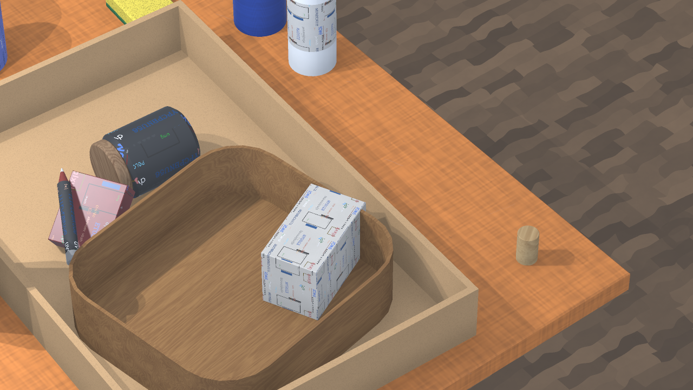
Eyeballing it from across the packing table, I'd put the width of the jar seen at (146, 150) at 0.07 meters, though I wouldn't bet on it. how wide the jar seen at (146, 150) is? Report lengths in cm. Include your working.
Depth ≈ 282.6 cm
Endpoints: (130, 123), (160, 185)
Size in pixels = √((160 − 130)² + (185 − 123)²) = 69 px
Focal length ≈ 2430 px
Real size = depth × size in pixels / focal length = 282.6 × 69 / 2430 = 8.0 cm
